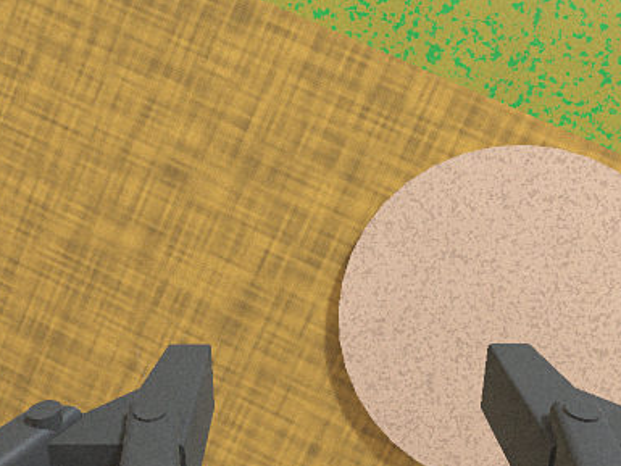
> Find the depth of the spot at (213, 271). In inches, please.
7.4 inches
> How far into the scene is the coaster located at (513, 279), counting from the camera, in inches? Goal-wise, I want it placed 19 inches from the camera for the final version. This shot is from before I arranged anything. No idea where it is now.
7 inches
